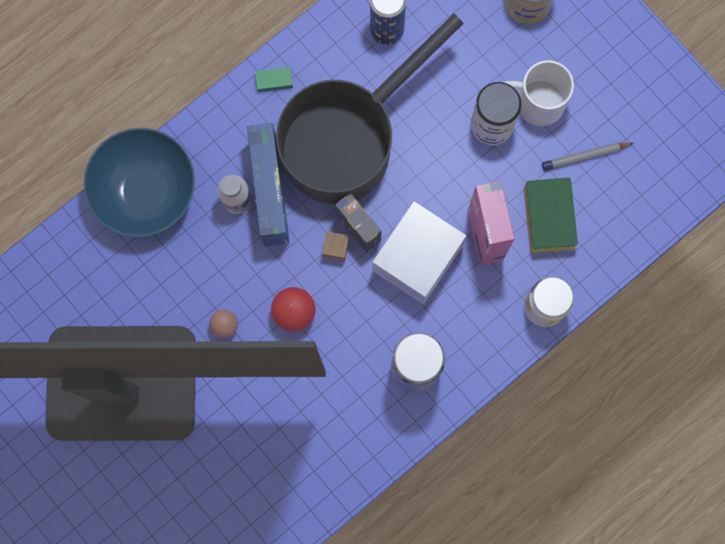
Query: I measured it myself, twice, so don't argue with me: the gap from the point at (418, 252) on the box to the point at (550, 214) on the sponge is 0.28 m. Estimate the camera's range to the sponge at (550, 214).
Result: 2.76 m
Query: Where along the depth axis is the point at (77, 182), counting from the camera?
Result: 4.09 m
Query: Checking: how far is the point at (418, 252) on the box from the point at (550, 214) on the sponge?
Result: 0.28 m
